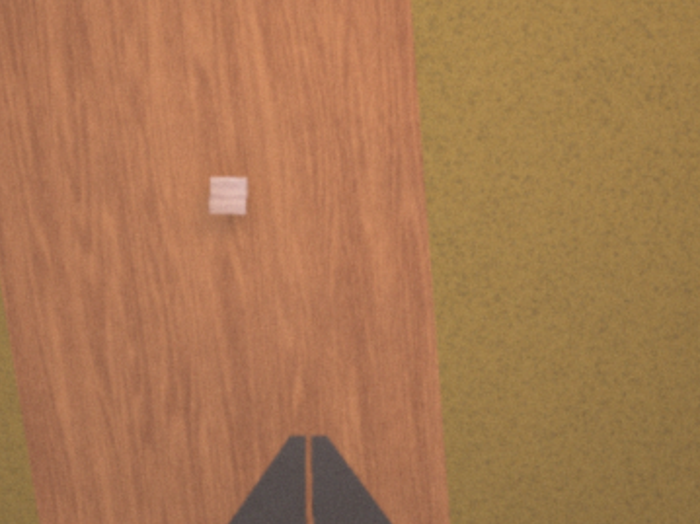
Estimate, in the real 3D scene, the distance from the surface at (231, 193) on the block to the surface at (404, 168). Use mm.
102 mm
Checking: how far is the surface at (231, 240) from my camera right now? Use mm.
367 mm
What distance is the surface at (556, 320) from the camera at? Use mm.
389 mm
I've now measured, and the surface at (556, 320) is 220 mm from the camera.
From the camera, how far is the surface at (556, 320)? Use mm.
220 mm
